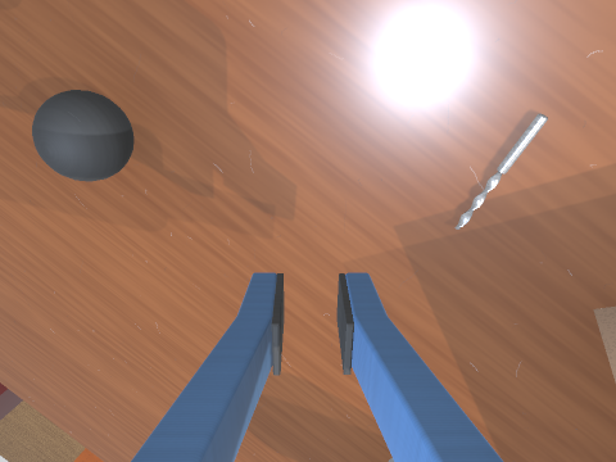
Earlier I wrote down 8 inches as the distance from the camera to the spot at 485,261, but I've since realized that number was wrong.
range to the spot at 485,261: 6.5 inches
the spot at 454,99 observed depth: 5.5 inches
